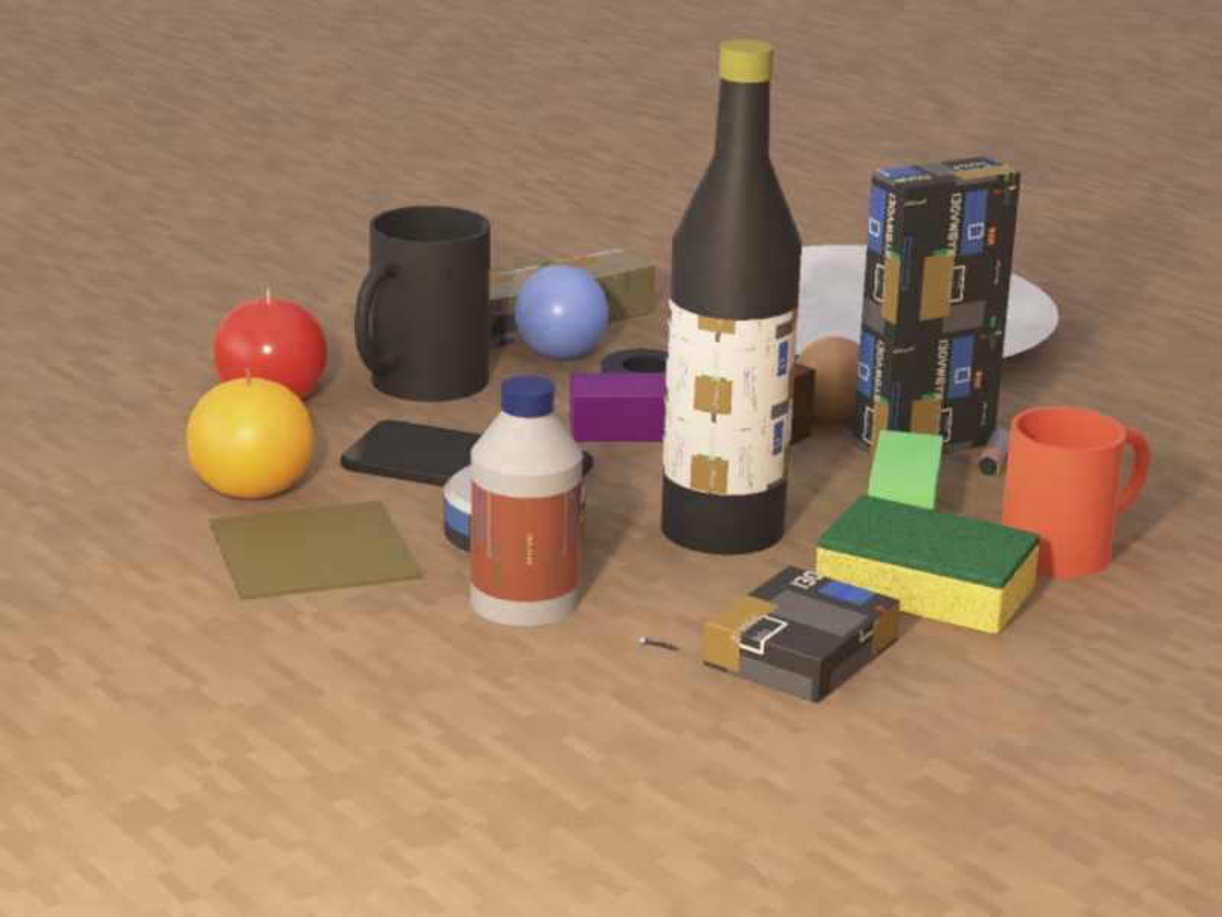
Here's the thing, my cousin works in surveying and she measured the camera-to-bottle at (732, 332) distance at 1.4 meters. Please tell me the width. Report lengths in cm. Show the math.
Depth ≈ 140.0 cm (your figure)
Endpoints: (671, 294), (797, 300)
Apparent span = √((797 - 671)² + (300 - 294)²) = 126 px
Focal length ≈ 2470 px
Actual span = depth · apparent span / focal length = 140.0 · 126 / 2470 = 7.1 cm
